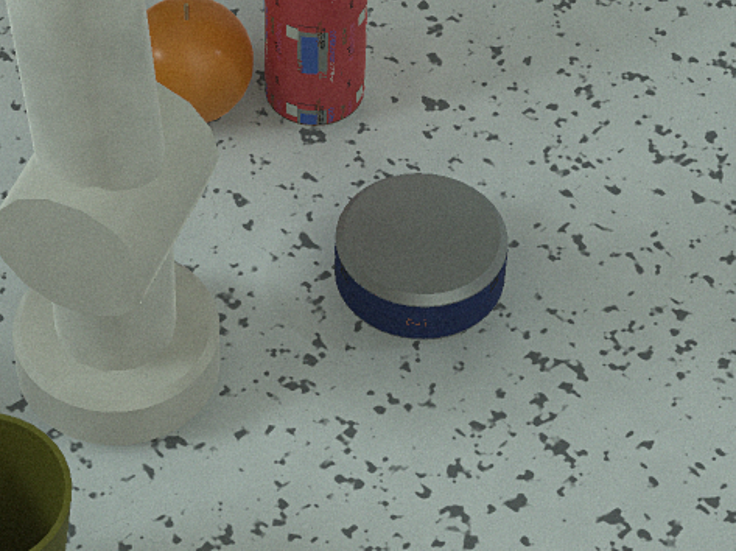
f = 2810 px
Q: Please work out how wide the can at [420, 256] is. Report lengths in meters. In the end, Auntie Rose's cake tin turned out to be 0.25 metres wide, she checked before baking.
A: I'd say 0.08 metres.
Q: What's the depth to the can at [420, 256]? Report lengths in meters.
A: Roughly 1.37 metres from the viewpoint.
